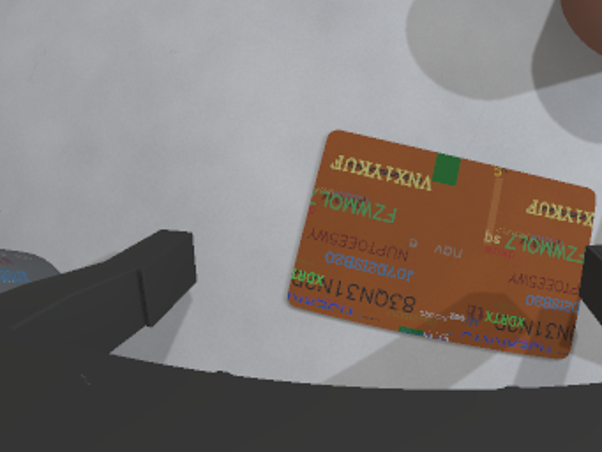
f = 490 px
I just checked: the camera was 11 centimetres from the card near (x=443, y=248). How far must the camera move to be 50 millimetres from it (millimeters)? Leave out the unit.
60
